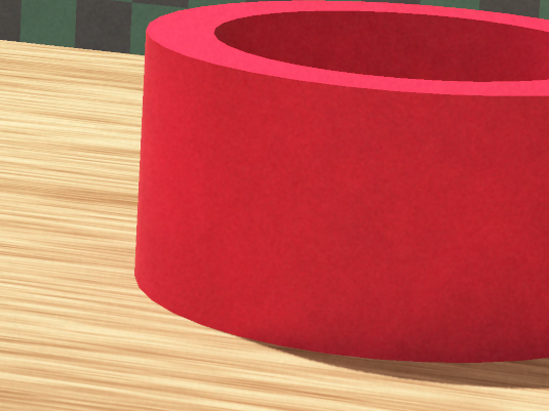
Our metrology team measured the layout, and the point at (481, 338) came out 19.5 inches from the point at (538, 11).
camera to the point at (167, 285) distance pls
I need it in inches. 23.4 inches
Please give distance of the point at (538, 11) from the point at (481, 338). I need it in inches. 19.5 inches
